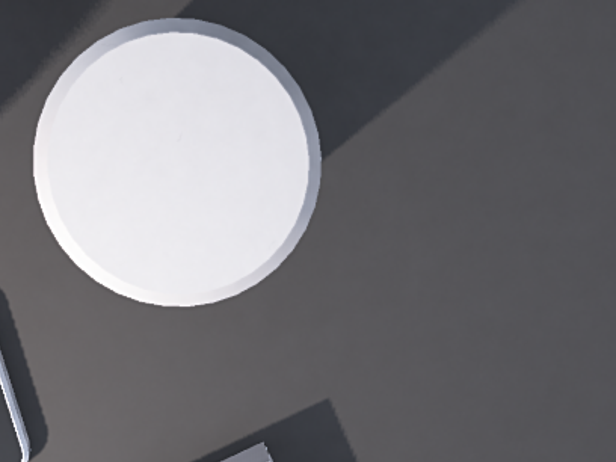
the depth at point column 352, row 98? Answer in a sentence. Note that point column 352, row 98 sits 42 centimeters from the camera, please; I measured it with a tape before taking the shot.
Seen from the camera, point column 352, row 98 lies at a depth of 42 centimeters.
